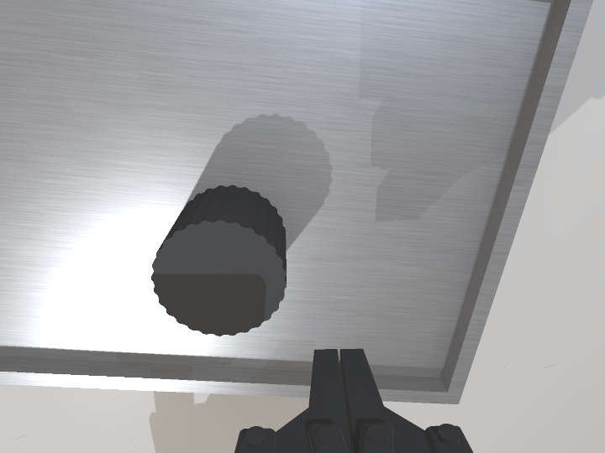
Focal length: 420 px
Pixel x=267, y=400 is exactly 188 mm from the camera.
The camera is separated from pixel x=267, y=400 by 188 mm.
